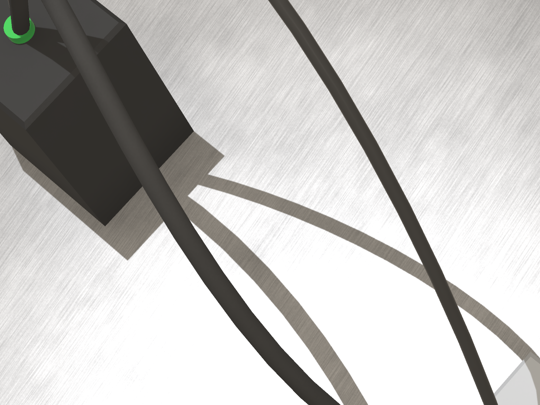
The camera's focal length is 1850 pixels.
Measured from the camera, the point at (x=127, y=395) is 846mm away.
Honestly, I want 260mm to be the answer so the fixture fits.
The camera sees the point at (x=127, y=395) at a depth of 846mm.
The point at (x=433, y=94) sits 869mm from the camera.
